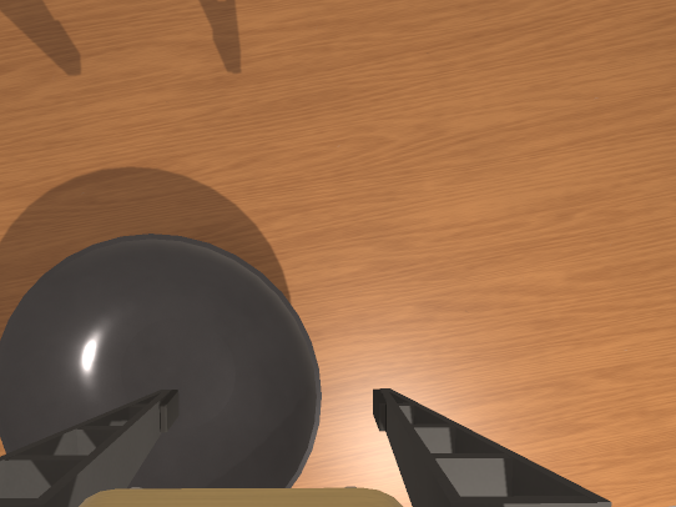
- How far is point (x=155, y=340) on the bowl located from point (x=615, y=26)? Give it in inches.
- ~14.5 inches
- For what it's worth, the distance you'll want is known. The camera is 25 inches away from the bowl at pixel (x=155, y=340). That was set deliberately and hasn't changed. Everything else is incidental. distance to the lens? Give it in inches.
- 25 inches
